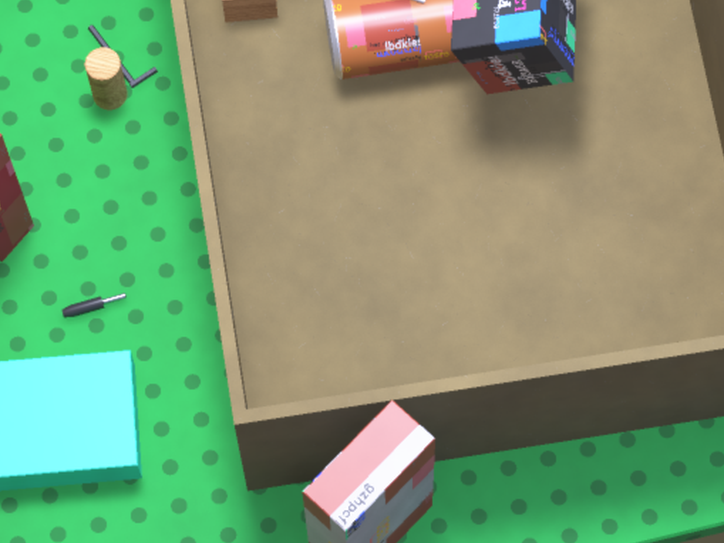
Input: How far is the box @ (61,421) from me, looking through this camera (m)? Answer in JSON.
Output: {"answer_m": 1.98}
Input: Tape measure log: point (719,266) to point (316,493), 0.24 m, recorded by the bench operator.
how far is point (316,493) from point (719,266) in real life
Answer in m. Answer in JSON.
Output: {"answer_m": 0.24}
